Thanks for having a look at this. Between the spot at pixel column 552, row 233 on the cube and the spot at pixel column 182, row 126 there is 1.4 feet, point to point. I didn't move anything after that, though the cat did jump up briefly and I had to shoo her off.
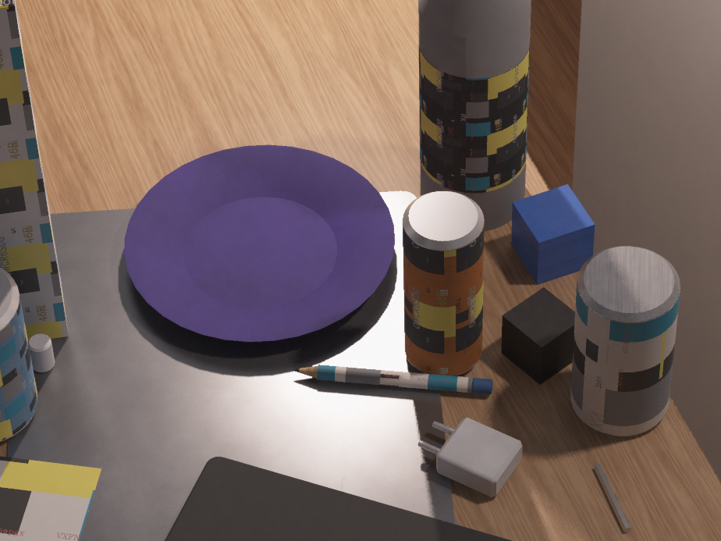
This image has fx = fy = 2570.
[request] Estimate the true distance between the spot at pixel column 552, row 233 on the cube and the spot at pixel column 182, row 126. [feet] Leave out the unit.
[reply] 1.4
